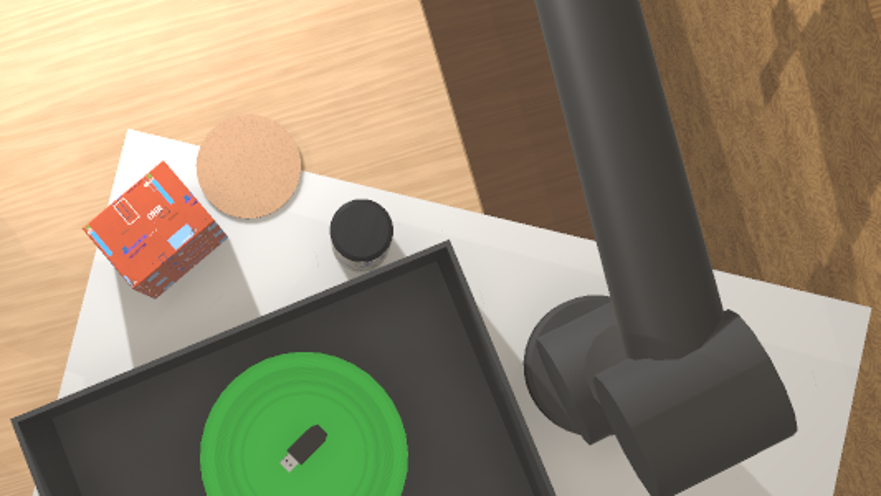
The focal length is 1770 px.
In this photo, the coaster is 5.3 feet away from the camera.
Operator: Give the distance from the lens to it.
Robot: 5.3 feet
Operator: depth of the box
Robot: 4.7 feet
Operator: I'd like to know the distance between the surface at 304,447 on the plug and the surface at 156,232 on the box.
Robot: 0.9 feet
